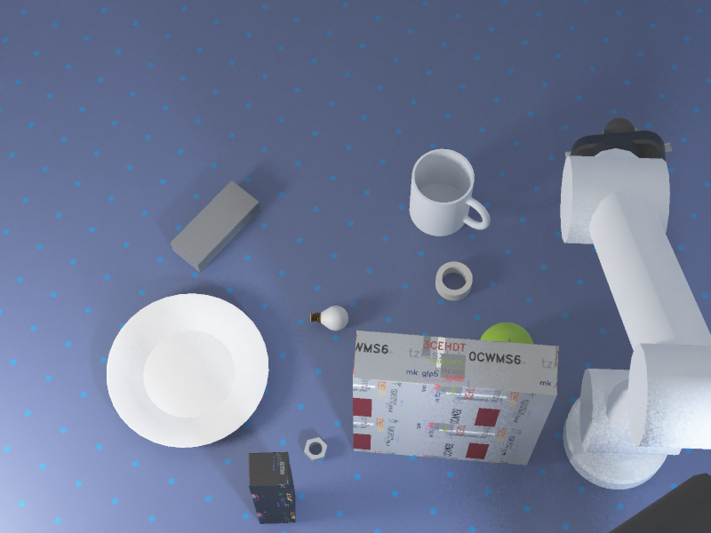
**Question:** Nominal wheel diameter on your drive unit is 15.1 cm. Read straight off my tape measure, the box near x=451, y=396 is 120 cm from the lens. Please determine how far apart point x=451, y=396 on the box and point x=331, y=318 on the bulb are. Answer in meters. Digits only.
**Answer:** 0.25

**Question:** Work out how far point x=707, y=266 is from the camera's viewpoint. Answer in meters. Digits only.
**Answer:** 1.47

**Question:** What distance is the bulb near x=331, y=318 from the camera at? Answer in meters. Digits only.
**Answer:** 1.42

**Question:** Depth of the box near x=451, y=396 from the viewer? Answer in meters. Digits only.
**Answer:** 1.2

